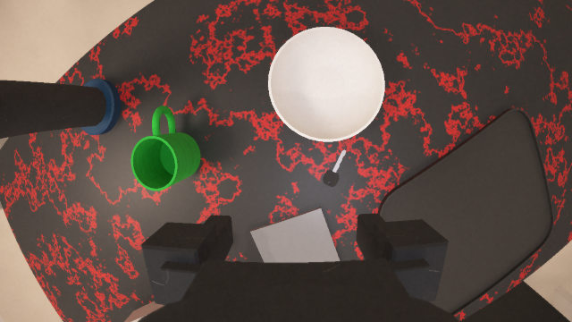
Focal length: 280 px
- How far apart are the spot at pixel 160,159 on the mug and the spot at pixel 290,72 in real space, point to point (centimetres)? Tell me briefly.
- Approximately 22.1 centimetres.
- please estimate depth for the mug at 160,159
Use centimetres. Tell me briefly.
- Roughly 37.6 centimetres.
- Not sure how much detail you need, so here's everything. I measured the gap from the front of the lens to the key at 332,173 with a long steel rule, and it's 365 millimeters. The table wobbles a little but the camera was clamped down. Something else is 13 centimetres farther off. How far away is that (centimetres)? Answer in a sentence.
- That comes to 49.5 centimetres.
